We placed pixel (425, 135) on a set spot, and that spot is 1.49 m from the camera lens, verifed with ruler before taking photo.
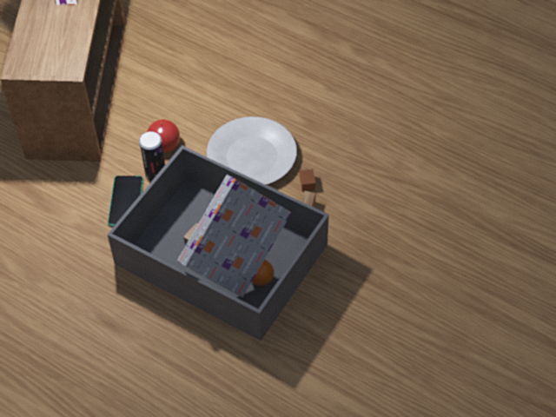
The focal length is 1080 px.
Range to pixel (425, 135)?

1.49 m.

